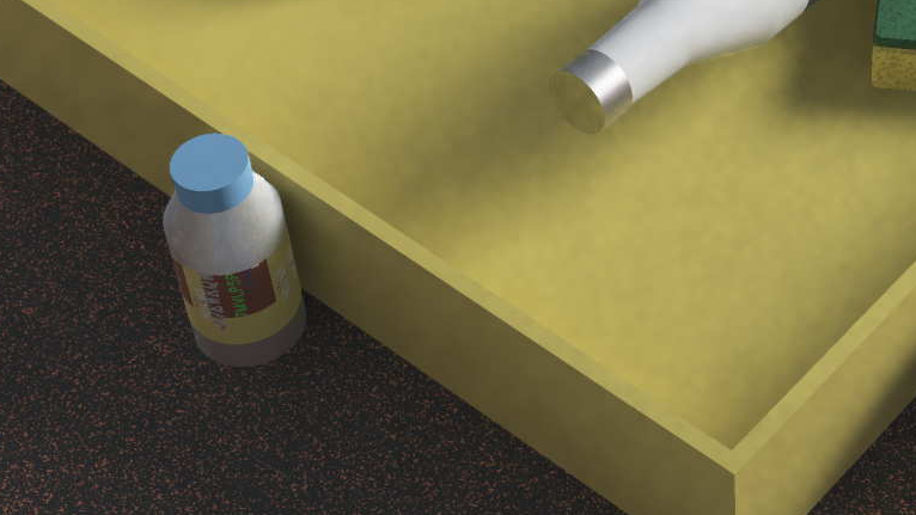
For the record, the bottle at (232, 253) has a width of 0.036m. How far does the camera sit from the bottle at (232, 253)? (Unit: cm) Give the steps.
Physical size ≈ 3.6 cm (as stated)
Opposite edges: (173, 264), (288, 235)
Size in the image = sqrt((288 - 173)^2 + (264 - 235)^2) = 119 px
Focal length ≈ 2350 px
Distance from the camera = focal length * physical size / size in the image = 2350 * 3.6 / 119 = 71.1 cm
